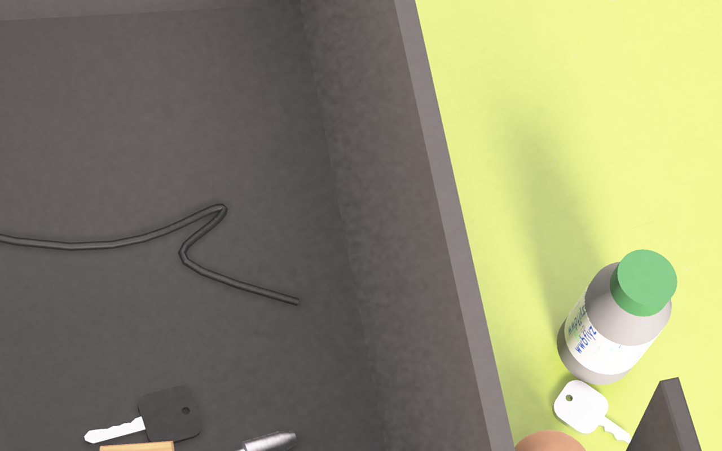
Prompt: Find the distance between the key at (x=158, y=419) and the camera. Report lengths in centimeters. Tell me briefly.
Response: The depth is 95.8 centimeters.

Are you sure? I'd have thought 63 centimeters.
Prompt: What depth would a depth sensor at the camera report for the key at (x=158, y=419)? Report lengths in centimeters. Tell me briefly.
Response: The depth is 95.8 centimeters.

